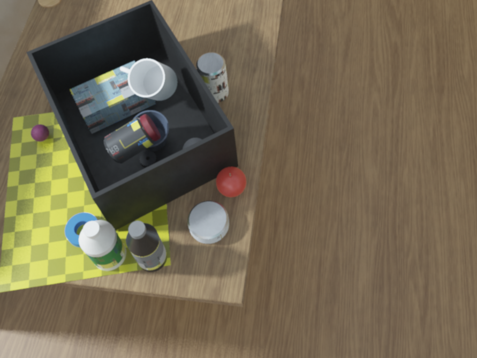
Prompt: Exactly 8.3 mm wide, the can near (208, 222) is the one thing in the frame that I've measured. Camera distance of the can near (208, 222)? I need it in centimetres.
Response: about 122 cm

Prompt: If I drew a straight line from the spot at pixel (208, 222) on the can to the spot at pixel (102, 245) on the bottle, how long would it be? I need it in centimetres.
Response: about 21.8 cm

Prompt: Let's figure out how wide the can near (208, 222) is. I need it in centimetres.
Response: That 8.3 mm doesn't fit this picture. I'd estimate 8.3 cm.

